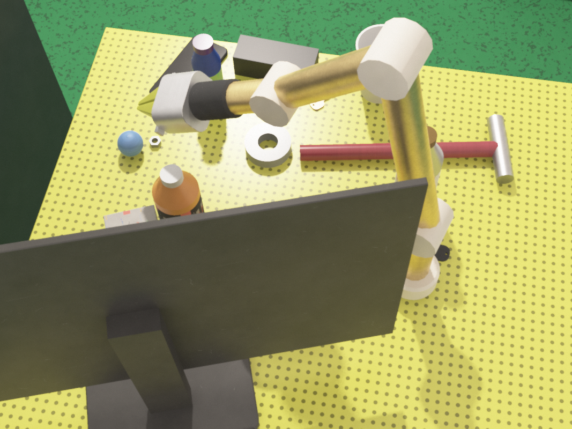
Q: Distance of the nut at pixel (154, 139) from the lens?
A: 1.312 m
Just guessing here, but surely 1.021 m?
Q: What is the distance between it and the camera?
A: 1.312 m
